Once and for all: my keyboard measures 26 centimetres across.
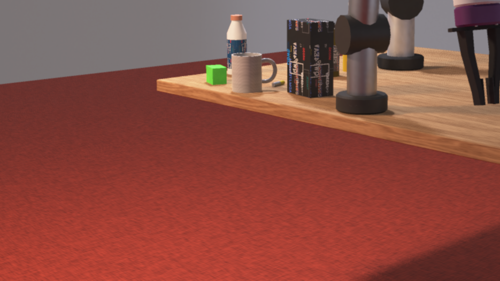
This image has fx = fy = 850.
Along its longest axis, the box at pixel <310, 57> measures 18 centimetres.
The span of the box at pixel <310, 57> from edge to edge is 11 centimetres.
